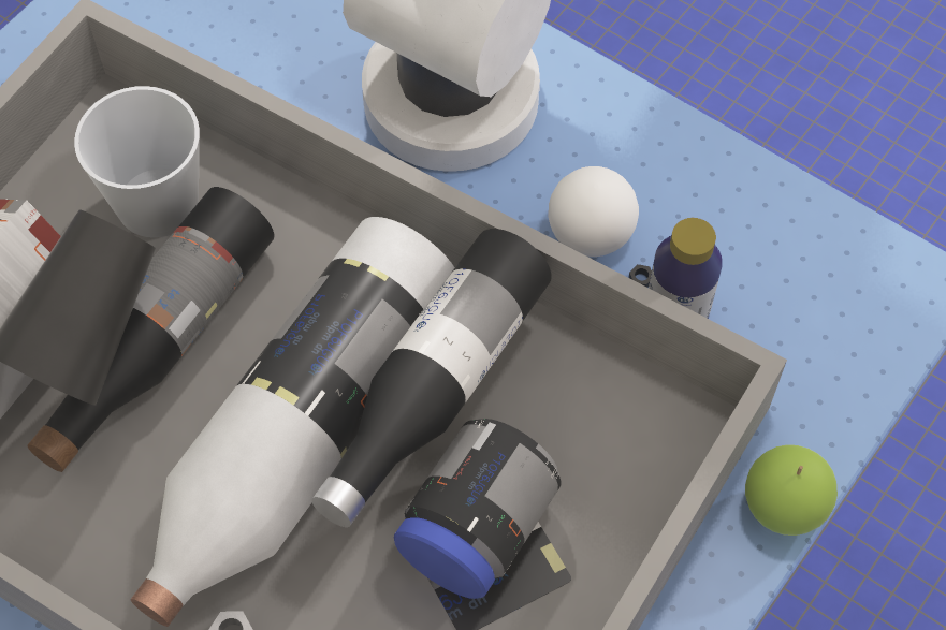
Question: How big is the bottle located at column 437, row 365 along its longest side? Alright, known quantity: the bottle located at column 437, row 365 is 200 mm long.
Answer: 200 mm

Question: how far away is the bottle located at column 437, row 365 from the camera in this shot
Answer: Approx. 902 mm

